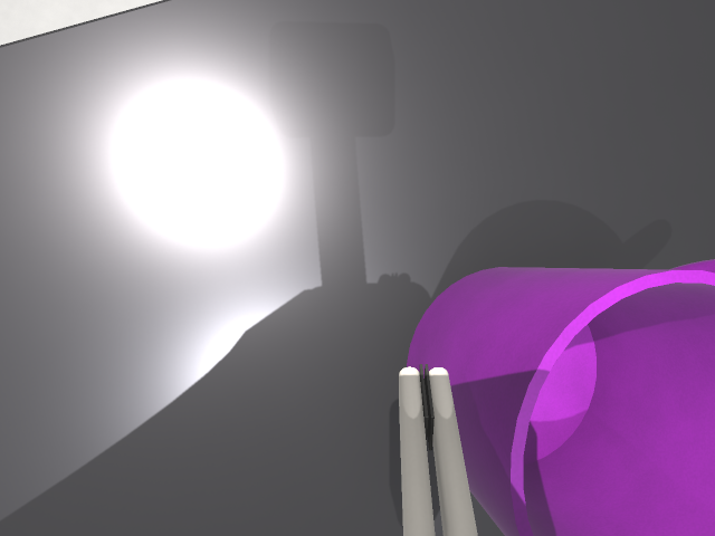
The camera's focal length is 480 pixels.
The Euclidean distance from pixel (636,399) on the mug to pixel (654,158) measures 11 centimetres.
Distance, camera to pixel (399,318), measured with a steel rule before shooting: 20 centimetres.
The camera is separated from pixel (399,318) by 20 centimetres.
